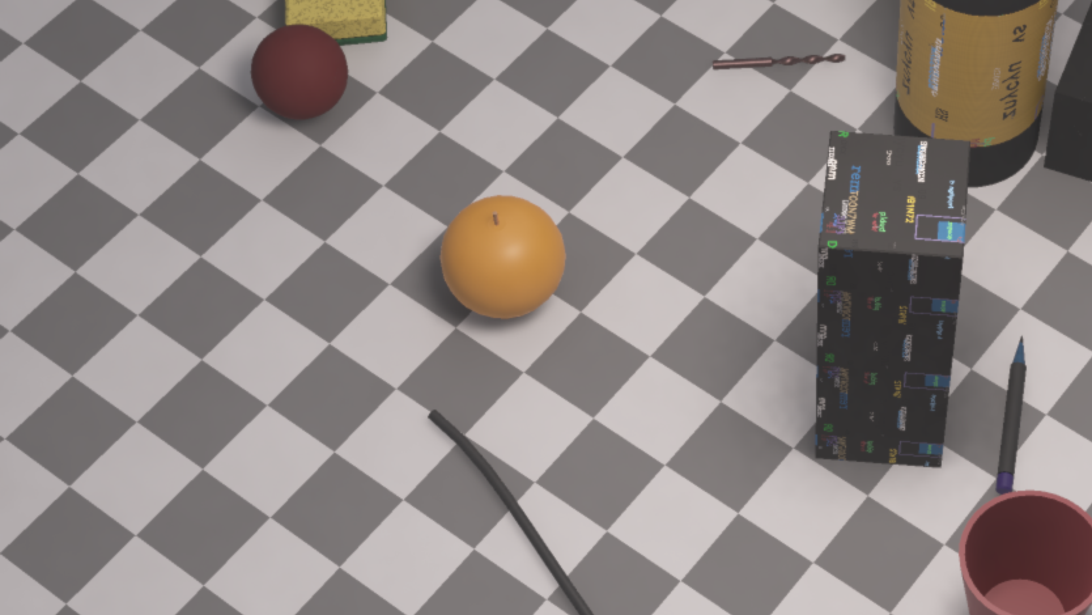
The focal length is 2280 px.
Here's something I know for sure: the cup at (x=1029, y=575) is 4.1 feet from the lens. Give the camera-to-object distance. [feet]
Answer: 4.1 feet
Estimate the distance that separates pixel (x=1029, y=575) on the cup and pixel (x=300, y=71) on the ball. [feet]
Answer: Around 1.8 feet
